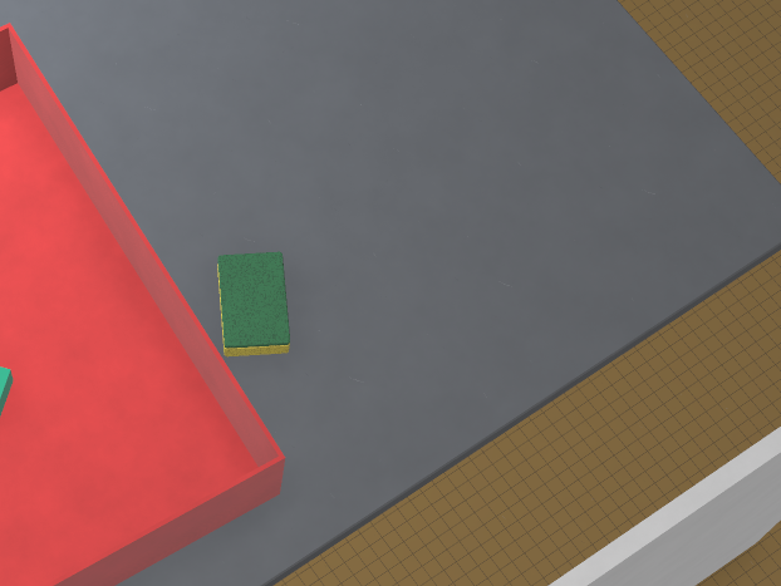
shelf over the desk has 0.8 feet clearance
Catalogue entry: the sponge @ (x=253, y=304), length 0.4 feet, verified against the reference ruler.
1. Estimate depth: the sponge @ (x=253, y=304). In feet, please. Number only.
6.7
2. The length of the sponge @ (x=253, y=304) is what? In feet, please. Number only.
0.4
